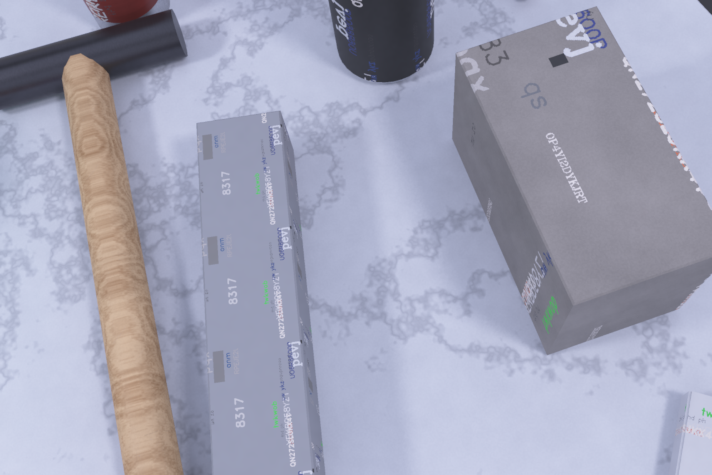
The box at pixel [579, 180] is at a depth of 32.1 centimeters.
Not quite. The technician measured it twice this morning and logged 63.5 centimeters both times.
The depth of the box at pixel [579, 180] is 63.5 centimeters.
